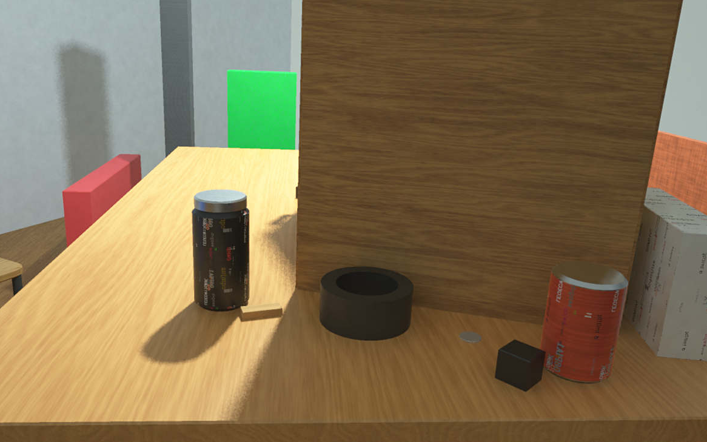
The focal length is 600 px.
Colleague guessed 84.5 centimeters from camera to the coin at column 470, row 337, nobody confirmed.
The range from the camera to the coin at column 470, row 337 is 70.5 centimeters.
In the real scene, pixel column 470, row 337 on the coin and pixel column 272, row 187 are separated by 77.4 centimeters, point to point.
